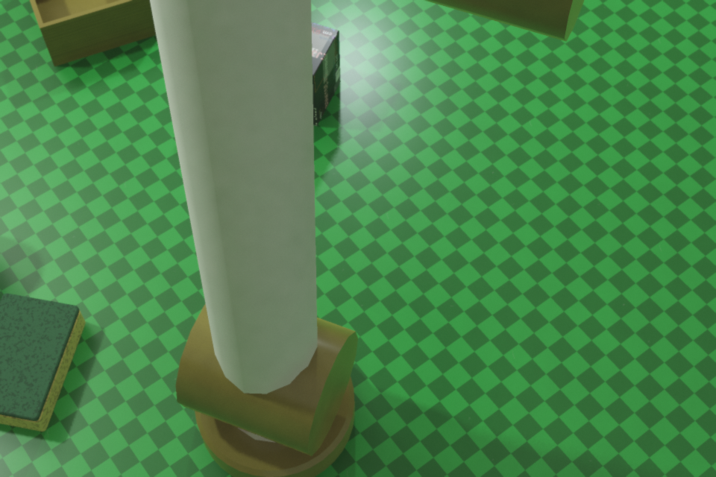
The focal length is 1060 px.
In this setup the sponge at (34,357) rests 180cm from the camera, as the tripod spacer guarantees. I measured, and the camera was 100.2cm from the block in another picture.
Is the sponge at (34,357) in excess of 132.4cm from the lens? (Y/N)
Y

